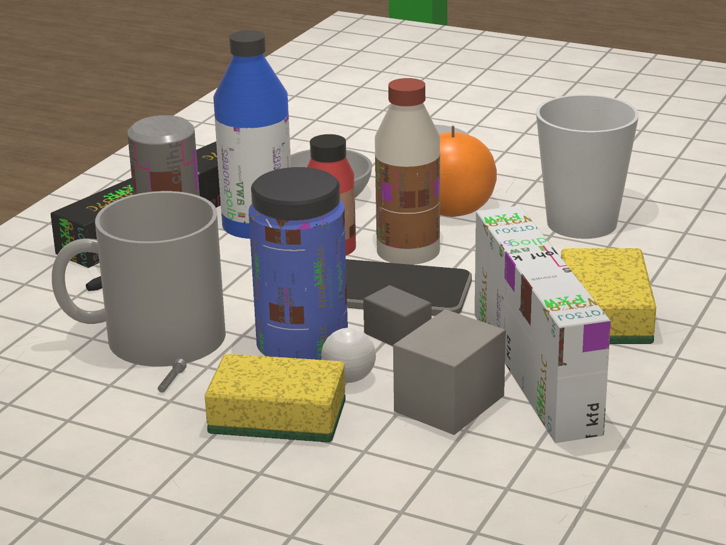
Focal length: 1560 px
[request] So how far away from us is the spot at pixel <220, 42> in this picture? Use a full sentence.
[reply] The spot at pixel <220, 42> is at a depth of 433.6 cm.
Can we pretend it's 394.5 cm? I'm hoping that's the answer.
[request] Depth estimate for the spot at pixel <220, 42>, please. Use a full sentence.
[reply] The camera sees the spot at pixel <220, 42> at a depth of 433.6 cm.
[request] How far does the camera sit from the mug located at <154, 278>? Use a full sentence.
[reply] The camera is separated from the mug located at <154, 278> by 113.6 cm.
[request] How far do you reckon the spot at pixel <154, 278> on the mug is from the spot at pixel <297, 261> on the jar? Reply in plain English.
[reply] Straight-line distance, the spot at pixel <154, 278> on the mug to the spot at pixel <297, 261> on the jar: 10.7 cm.
